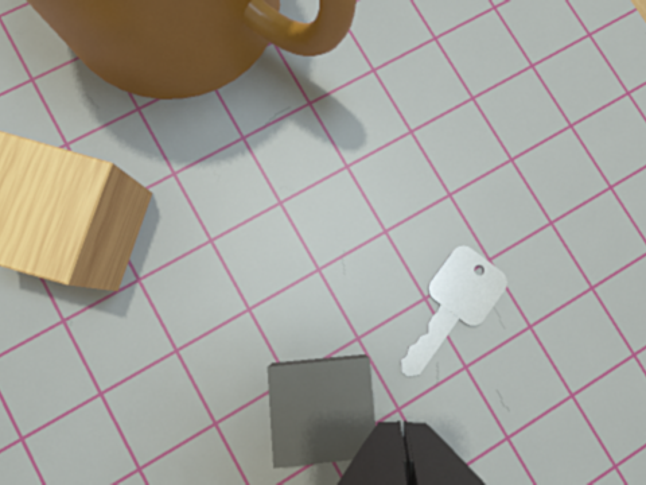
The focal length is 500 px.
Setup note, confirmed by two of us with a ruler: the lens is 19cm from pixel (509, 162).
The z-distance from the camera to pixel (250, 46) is 18cm.
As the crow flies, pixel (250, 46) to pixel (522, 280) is 13cm.
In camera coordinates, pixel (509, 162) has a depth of 19cm.
